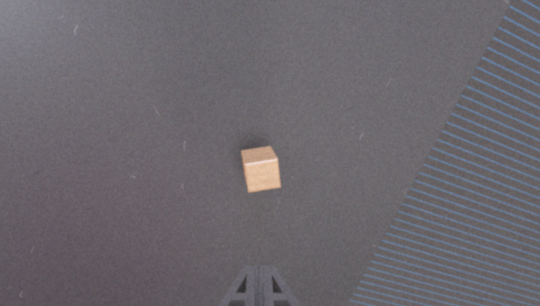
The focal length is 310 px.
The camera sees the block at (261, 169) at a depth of 0.292 metres.
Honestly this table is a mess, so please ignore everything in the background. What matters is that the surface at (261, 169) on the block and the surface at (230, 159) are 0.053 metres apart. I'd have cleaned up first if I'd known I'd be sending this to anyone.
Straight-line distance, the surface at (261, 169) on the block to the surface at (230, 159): 0.053 metres.
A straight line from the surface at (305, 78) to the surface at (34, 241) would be 0.333 metres long.
